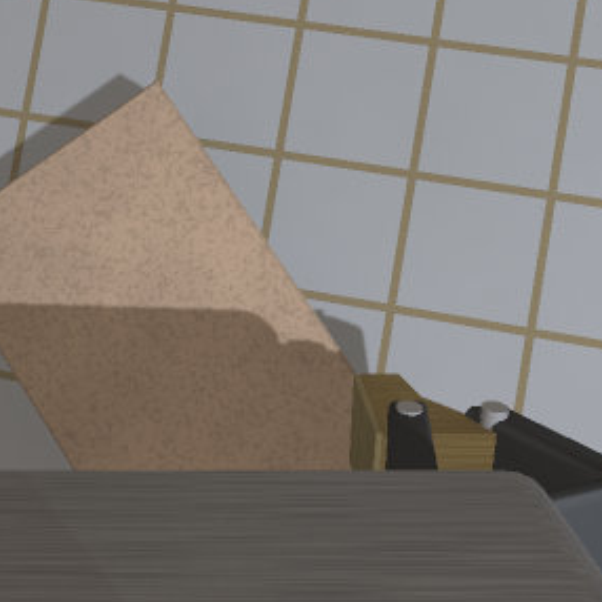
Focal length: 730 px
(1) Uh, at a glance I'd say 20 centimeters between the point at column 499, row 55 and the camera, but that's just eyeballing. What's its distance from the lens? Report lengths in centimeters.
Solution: 18.8 centimeters or so.
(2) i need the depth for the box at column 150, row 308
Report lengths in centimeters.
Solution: It's roughly 16.4 centimeters from the lens.
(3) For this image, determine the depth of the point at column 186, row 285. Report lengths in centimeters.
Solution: About 16.4 centimeters from the camera.
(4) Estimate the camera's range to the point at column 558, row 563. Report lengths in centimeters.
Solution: It's roughly 8.3 centimeters from the lens.
